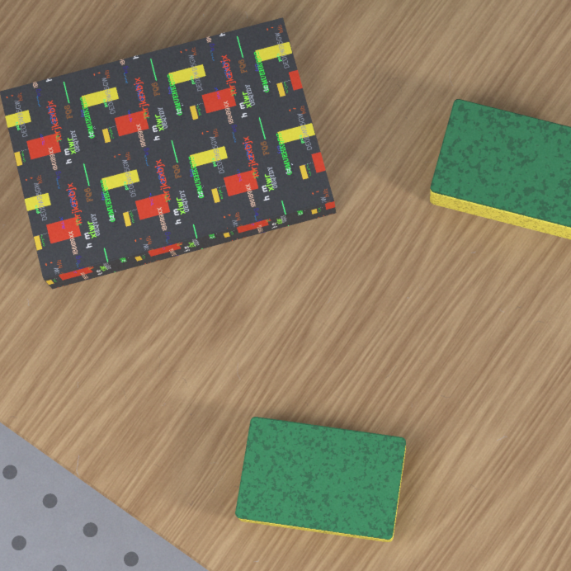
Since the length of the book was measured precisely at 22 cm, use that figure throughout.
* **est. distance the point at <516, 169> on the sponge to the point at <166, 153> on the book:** 26 cm.
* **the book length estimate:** 22 cm.
